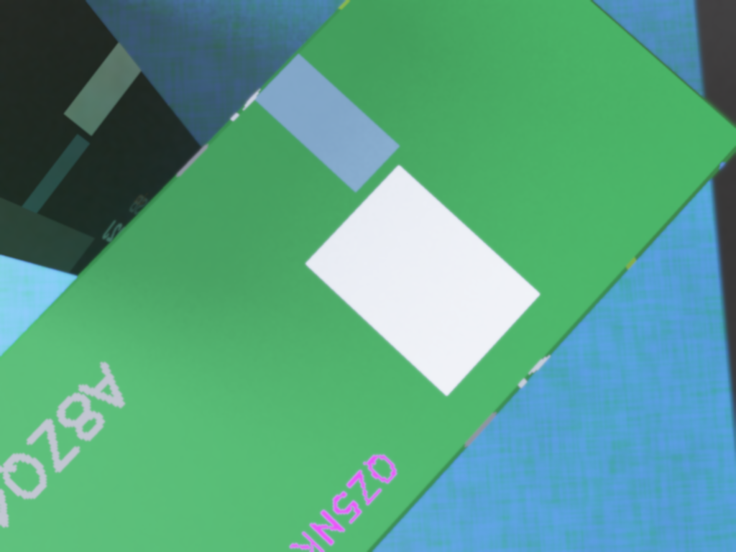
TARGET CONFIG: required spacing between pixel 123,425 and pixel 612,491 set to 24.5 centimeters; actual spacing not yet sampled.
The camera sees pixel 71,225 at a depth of 24.9 centimeters.
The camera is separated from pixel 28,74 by 17.9 centimeters.
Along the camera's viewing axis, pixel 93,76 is 20.4 centimeters out.
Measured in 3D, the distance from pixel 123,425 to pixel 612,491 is 25.9 centimeters.
